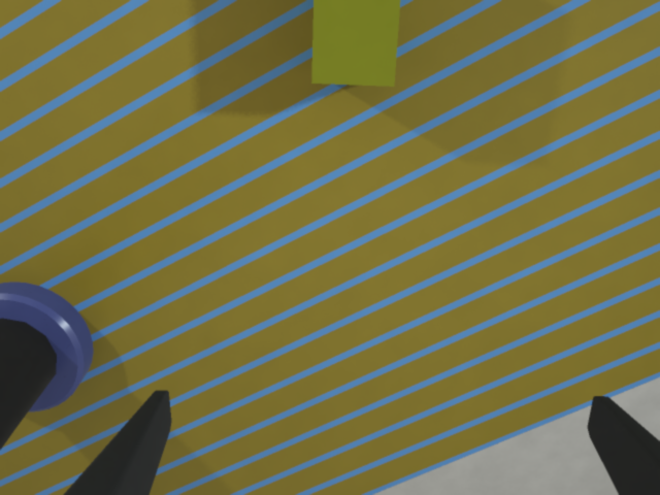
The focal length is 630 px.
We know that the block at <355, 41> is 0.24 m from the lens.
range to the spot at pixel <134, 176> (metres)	0.3
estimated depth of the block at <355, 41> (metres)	0.24
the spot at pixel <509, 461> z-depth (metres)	1.21
